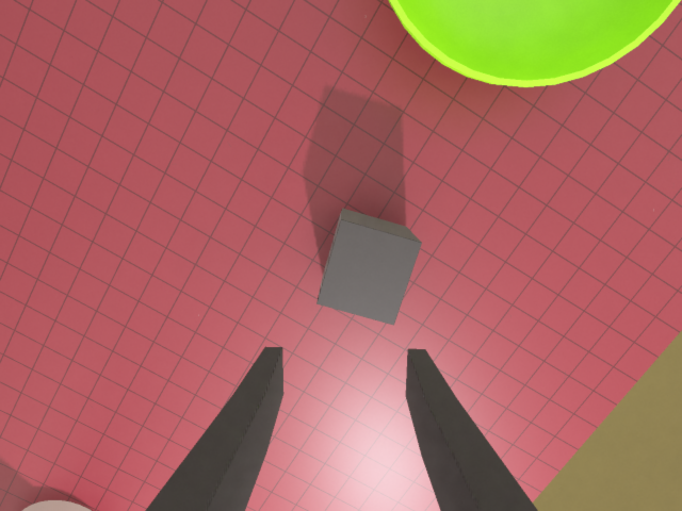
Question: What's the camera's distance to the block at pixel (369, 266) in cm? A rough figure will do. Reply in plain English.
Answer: Roughly 21cm from the viewpoint.

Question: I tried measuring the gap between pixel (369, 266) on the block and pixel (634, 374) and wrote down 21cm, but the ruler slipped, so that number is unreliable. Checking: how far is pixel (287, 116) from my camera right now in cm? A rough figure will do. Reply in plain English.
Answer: The camera is 25cm from pixel (287, 116).

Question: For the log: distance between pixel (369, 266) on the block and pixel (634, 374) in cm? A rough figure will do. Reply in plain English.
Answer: 22cm or so.

